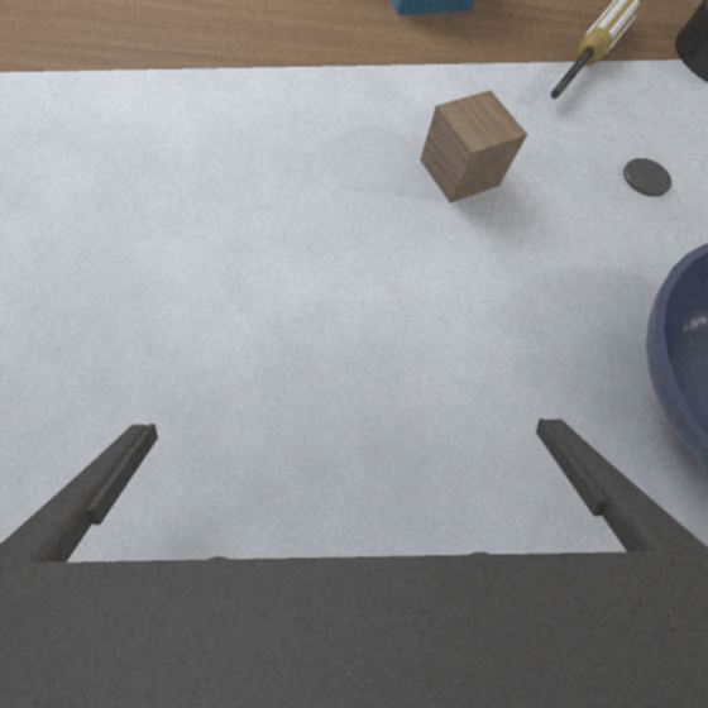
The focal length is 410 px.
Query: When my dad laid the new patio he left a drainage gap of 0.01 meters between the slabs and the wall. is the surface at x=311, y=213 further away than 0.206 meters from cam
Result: nope
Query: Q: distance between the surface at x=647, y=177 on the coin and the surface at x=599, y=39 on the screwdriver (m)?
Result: 0.076
